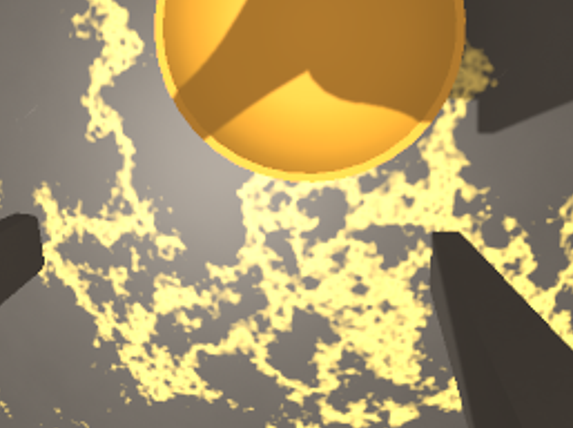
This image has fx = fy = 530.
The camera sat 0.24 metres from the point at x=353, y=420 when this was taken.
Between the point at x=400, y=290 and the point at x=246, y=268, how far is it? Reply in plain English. Measured in 3D, the distance from the point at x=246, y=268 to the point at x=400, y=290 is 0.064 metres.
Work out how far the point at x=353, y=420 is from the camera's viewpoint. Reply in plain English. The z-distance from the camera to the point at x=353, y=420 is 0.24 metres.
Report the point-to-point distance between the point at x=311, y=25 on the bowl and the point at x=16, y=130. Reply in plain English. Straight-line distance, the point at x=311, y=25 on the bowl to the point at x=16, y=130: 0.14 metres.
